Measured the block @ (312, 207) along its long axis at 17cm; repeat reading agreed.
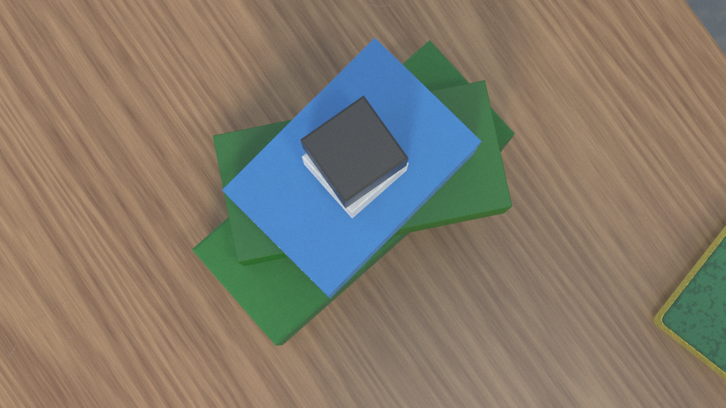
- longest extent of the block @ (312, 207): 17cm
